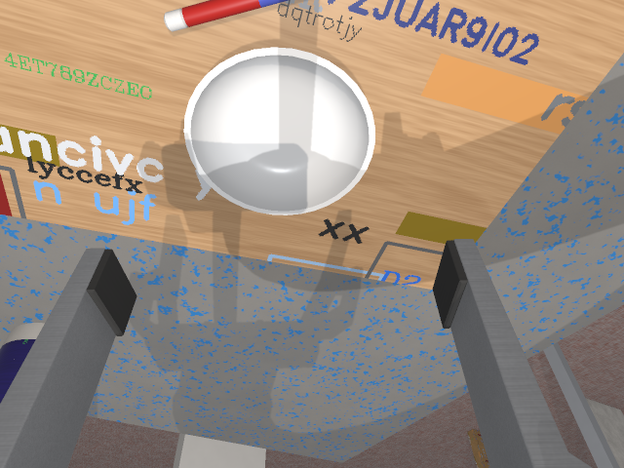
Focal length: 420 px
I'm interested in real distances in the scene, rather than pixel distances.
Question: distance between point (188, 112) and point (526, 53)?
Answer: Around 15.6cm.

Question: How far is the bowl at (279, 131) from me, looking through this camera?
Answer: Estimated at 21.3cm.

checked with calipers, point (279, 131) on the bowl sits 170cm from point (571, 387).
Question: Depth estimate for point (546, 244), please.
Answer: 27.6cm from the camera.

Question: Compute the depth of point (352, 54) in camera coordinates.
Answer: It's 18.6cm away.

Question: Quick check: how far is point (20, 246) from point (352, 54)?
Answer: 23.6cm

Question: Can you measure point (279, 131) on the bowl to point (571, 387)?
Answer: That's given as 170cm.

